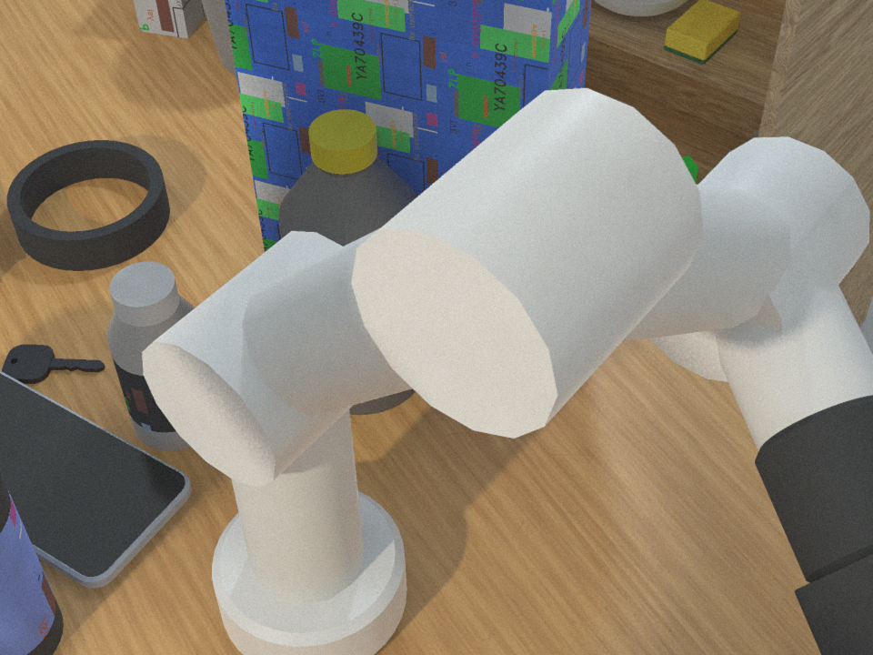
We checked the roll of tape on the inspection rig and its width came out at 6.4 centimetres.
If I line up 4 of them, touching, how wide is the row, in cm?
25.6
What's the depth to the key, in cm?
49.2
